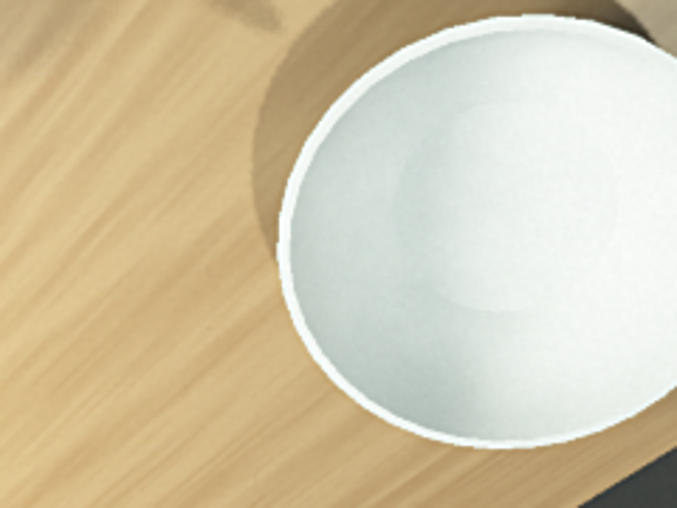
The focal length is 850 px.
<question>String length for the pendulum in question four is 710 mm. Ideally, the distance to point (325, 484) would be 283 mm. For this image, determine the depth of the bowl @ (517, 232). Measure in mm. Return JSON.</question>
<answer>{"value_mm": 265}</answer>
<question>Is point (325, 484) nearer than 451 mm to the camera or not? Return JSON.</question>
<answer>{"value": true}</answer>
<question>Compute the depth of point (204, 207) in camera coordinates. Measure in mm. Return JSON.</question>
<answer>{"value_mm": 275}</answer>
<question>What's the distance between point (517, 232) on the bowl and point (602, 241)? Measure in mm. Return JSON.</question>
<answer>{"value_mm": 27}</answer>
